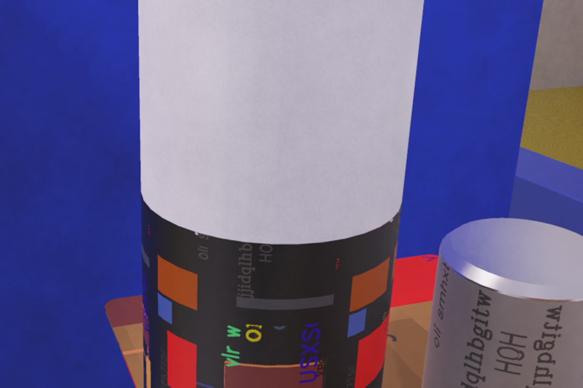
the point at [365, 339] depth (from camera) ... 0.28 m
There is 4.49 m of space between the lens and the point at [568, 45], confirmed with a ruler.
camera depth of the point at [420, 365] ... 0.47 m
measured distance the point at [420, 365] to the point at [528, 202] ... 1.83 m
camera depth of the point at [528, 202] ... 2.21 m
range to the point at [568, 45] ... 4.49 m
